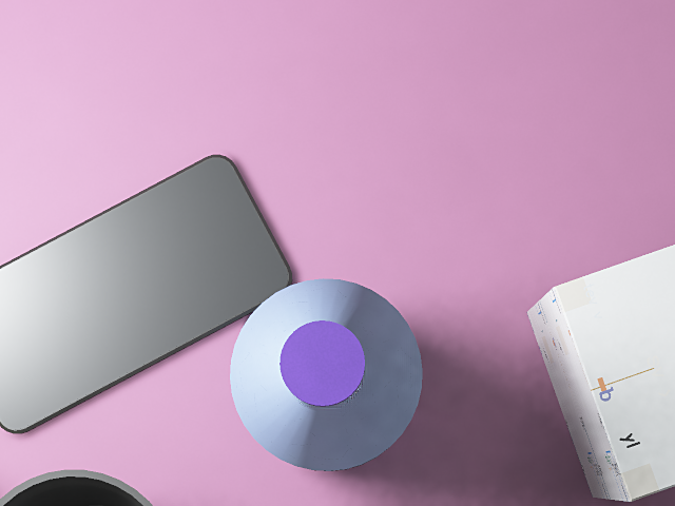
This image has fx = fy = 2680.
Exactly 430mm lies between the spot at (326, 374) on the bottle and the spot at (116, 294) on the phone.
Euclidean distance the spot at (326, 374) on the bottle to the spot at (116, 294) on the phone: 430mm
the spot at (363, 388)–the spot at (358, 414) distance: 20mm
